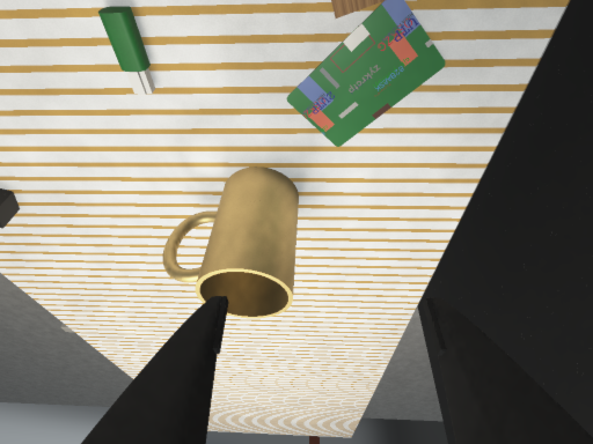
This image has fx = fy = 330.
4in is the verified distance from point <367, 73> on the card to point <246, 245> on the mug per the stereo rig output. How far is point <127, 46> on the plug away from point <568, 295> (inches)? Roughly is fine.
22in

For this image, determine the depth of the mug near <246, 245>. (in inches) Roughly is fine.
6in

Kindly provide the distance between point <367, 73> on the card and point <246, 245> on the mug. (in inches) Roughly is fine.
4in

